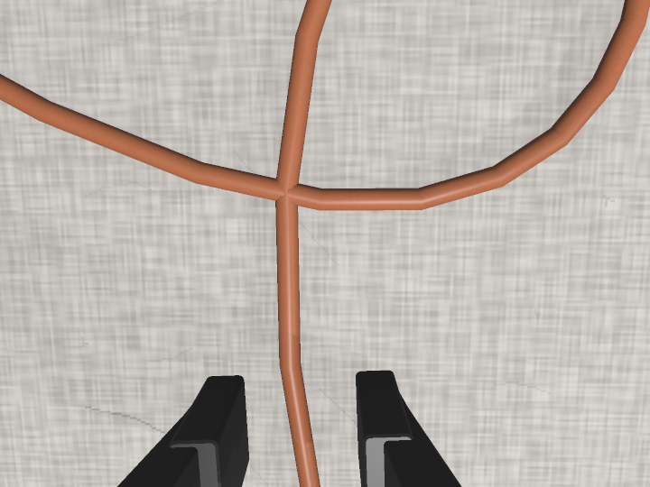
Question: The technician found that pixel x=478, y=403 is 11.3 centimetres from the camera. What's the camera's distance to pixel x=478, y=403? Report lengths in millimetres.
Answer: 113 millimetres

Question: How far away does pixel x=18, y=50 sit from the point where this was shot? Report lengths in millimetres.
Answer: 104 millimetres

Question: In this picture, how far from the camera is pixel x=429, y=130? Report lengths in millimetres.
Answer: 104 millimetres

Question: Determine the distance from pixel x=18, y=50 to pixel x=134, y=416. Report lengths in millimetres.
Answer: 77 millimetres

